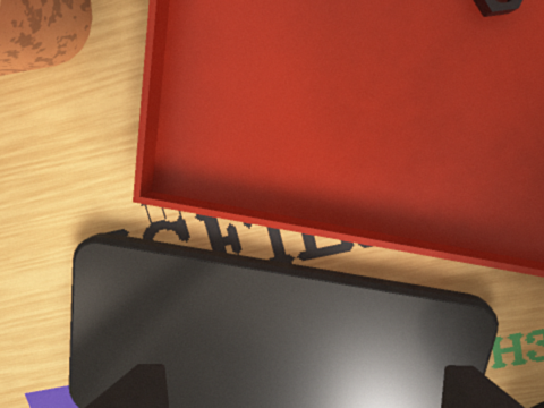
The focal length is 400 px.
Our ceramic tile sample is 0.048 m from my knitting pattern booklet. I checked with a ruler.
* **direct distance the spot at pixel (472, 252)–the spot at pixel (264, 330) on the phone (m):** 0.077
